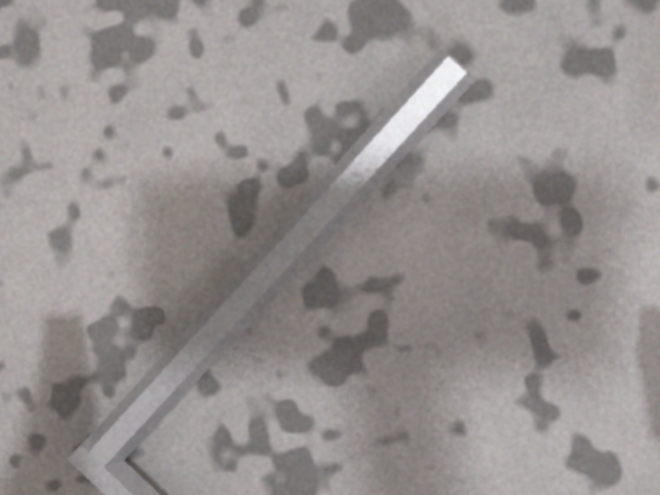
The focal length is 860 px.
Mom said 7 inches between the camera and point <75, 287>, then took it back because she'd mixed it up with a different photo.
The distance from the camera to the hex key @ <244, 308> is 5 inches.
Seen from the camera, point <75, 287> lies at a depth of 5 inches.
